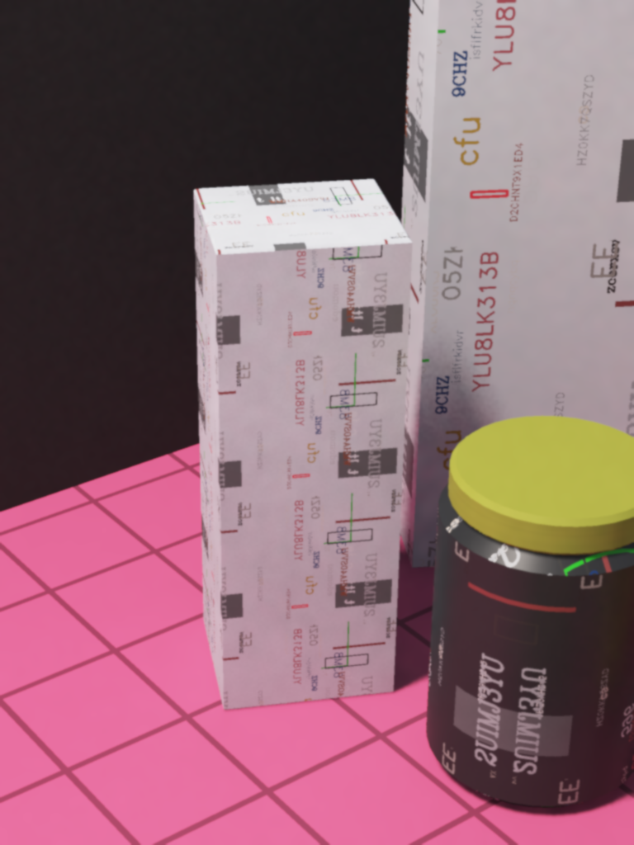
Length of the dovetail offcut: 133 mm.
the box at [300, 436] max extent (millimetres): 212
